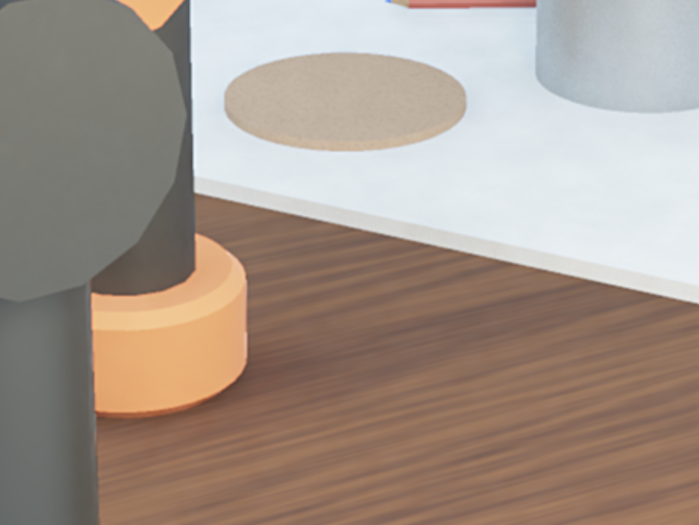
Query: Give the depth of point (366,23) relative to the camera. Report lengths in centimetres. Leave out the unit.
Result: 121.3
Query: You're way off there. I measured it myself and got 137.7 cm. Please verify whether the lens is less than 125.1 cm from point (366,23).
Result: no
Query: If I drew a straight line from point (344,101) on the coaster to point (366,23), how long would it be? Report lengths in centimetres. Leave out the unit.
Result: 10.7
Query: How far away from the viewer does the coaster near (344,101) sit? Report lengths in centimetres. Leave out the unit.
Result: 127.8
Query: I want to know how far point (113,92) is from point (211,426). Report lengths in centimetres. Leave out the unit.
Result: 31
